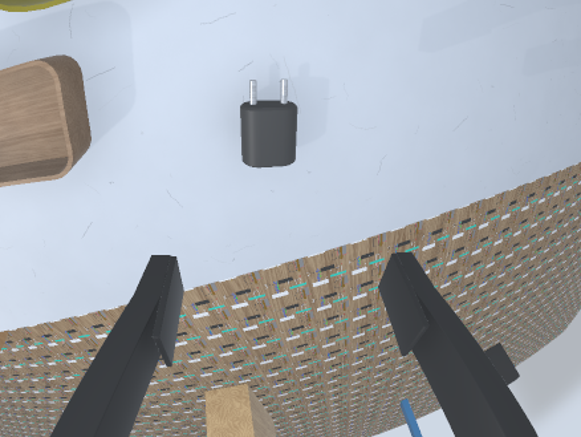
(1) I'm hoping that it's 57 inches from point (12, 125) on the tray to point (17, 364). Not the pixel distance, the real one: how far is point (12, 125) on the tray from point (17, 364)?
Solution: 77.6 inches.
